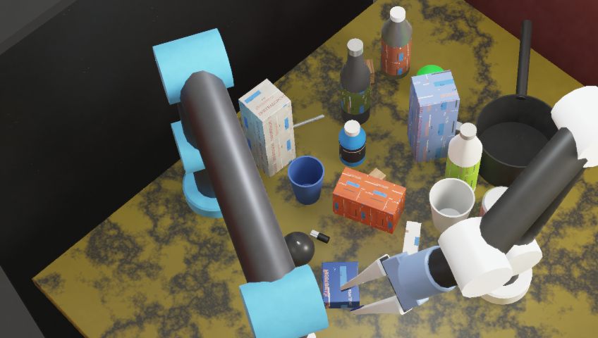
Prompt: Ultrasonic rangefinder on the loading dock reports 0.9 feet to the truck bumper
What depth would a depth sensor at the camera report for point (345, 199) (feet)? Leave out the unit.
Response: 6.9

